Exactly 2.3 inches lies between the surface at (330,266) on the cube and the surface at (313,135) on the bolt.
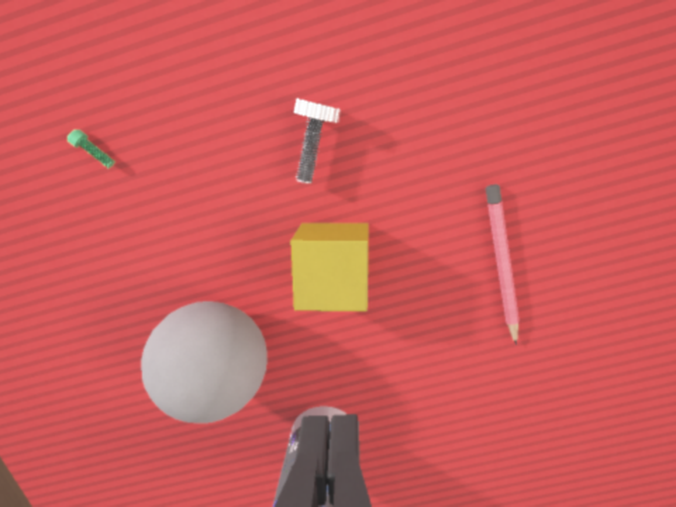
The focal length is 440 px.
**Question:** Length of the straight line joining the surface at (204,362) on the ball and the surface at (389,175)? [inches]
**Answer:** 4.7

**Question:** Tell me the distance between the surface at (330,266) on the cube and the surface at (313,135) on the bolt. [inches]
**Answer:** 2.3

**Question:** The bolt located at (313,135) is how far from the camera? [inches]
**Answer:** 7.8

